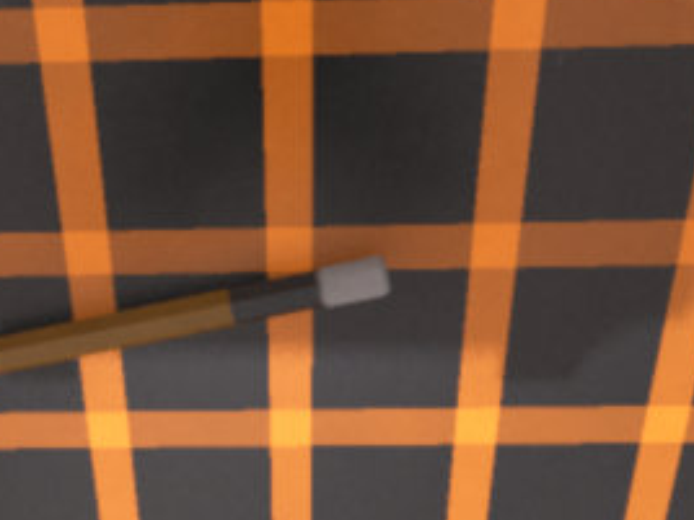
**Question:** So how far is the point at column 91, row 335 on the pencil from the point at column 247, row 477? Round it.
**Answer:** 5 centimeters

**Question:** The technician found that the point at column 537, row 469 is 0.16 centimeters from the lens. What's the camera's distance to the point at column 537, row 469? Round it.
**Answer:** I think there's been a mix-up: it looks like 19 centimeters, not 0.16 centimeters.

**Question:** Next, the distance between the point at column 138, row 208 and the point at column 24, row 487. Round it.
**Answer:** 7 centimeters

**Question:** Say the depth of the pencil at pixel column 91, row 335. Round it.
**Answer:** 17 centimeters

